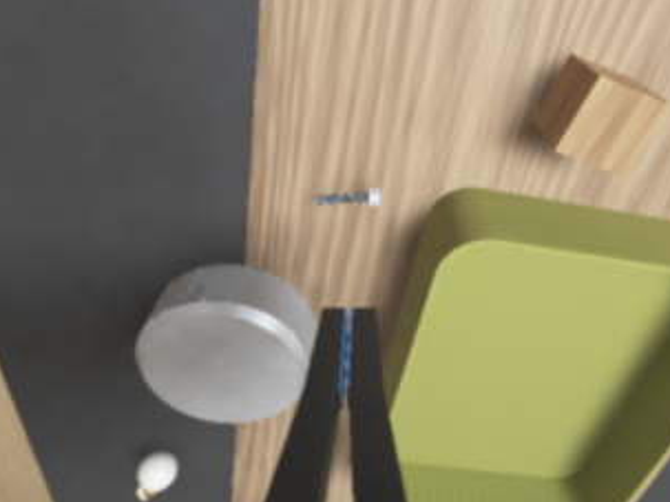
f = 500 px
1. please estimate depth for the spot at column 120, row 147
23 cm.
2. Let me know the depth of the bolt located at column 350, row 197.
22.8 cm.
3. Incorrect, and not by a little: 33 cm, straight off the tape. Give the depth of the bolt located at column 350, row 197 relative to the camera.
33 cm.
